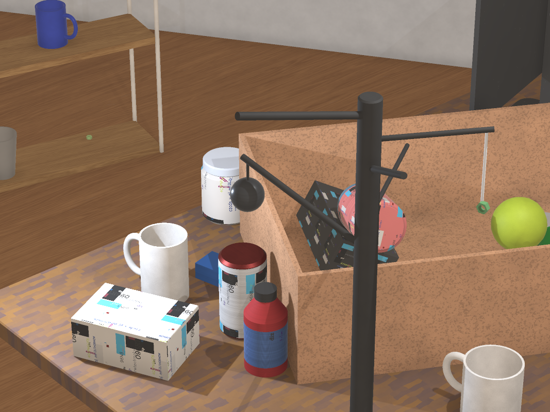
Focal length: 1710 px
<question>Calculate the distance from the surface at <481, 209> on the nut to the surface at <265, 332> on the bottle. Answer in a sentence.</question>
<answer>That's roughly 0.42 m.</answer>
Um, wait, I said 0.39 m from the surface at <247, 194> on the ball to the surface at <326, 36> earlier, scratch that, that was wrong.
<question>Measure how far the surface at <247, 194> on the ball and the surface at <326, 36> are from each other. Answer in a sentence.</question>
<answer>That's roughly 2.81 m.</answer>
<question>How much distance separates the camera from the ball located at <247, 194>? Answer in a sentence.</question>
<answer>The depth is 2.04 m.</answer>
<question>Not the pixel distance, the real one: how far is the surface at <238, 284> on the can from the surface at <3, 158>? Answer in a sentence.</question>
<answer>My estimate is 1.92 m.</answer>
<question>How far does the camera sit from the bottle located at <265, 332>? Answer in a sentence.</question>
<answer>I'd estimate 2.24 m.</answer>
